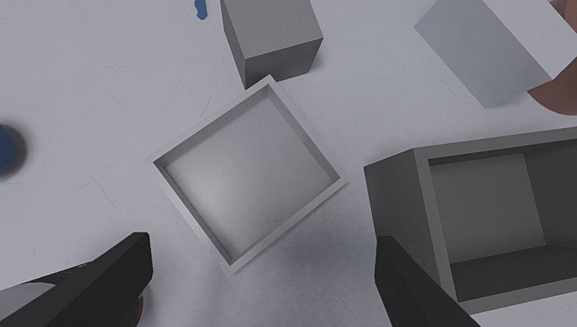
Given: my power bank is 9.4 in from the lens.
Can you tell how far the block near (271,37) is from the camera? 7.8 in
